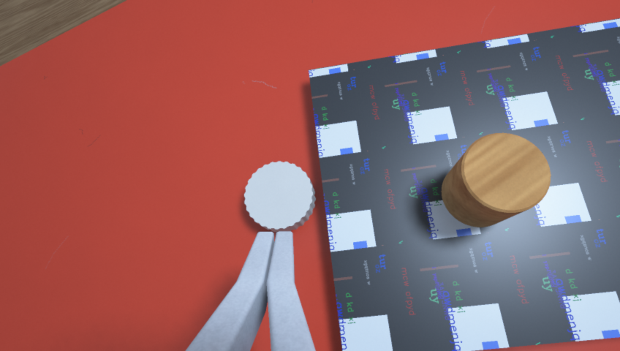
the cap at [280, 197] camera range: 192 millimeters
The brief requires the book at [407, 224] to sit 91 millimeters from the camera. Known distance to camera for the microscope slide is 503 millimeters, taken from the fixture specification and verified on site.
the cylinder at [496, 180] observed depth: 142 millimeters
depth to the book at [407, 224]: 179 millimeters
